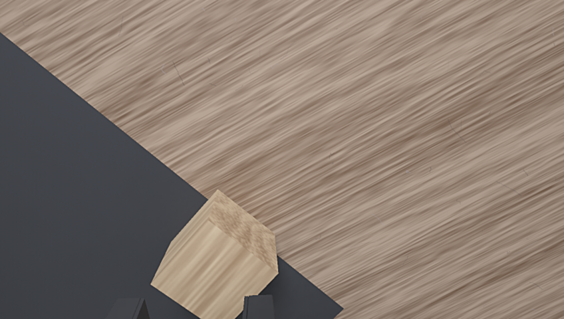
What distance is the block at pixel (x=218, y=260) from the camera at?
The depth is 134mm.
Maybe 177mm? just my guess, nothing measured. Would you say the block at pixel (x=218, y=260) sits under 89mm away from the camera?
No
